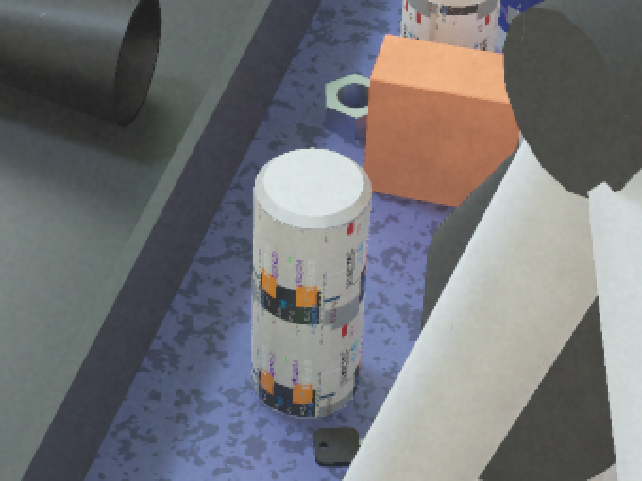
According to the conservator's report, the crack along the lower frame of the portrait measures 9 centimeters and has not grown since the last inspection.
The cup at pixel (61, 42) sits 125 centimeters from the camera.
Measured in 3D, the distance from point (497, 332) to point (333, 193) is 36 centimeters.
